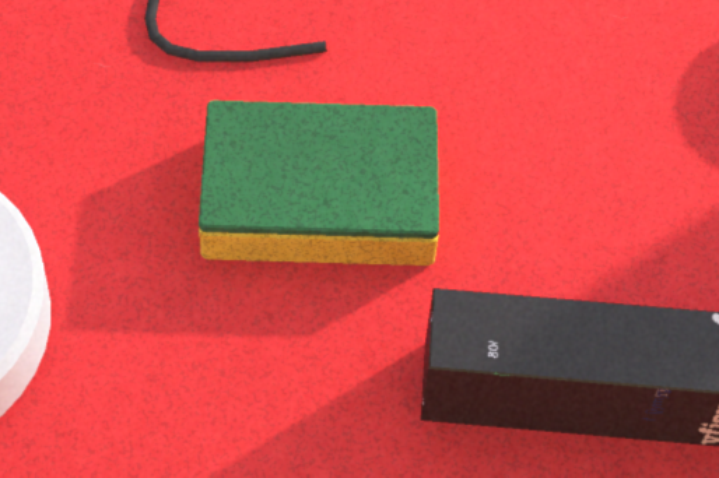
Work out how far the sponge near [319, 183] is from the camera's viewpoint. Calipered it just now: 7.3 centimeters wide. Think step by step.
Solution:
Physical size: about 7.3 cm (as stated)
Edges: (317, 262), (322, 104)
Size in pixels = sqrt((322 - 317)^2 + (262 - 104)^2) = 158 px
Focal length: about 1750 px
Distance from the camera = focal length * physical size / size in pixels = 1750 * 7.3 / 158 = 80.9 cm
